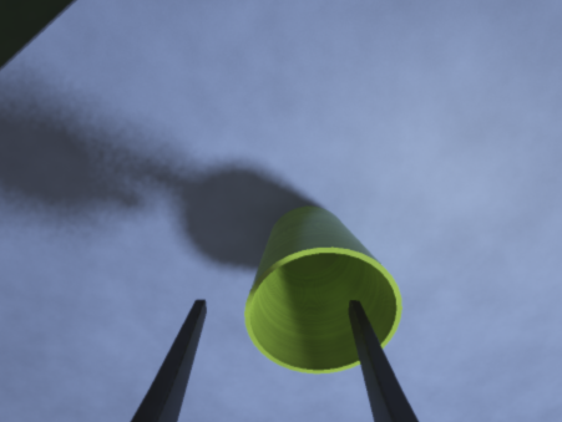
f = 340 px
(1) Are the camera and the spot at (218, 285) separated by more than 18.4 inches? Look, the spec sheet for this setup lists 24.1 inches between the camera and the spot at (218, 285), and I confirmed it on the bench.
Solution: yes
